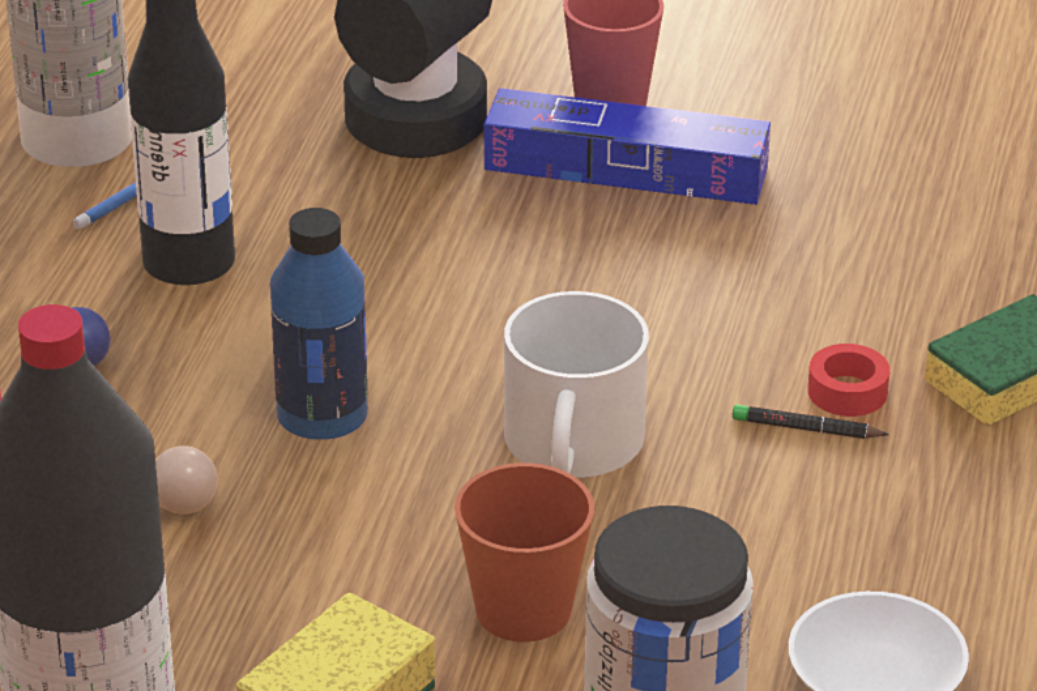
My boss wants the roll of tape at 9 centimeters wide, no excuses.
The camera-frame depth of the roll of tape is 198 centimeters.
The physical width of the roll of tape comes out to 5 centimeters.
